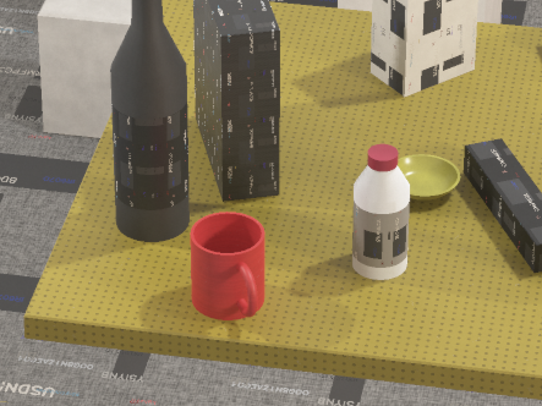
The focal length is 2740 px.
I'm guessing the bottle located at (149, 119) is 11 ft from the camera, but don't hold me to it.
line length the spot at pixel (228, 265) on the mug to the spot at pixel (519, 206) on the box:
1 ft.
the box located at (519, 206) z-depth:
9 ft.
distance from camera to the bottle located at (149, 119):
9 ft.
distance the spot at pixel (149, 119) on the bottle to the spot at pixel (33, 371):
5 ft.
